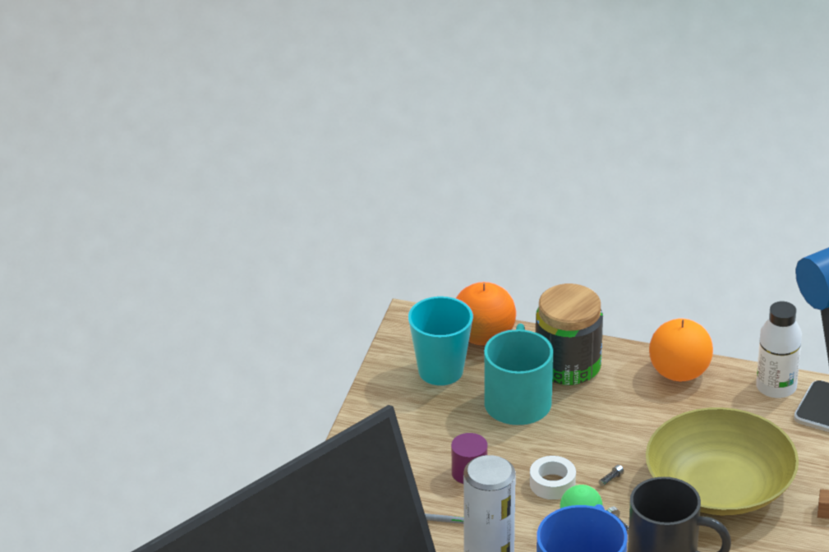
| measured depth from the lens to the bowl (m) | 3.24 |
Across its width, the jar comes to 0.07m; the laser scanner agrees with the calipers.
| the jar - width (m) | 0.07 |
